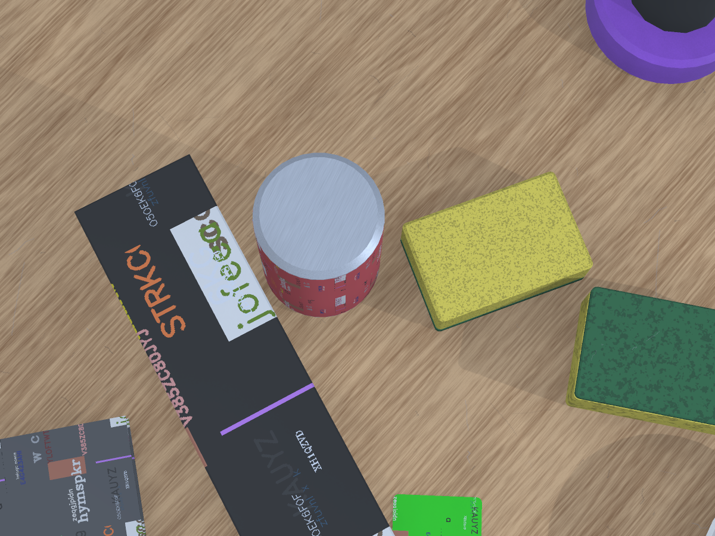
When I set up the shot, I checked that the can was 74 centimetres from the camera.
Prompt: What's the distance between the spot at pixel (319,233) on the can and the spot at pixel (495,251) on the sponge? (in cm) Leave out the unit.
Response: 13

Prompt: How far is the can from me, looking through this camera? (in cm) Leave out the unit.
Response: 74

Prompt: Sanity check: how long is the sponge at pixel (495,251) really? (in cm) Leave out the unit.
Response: 10

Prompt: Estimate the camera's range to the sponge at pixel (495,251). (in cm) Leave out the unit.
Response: 82

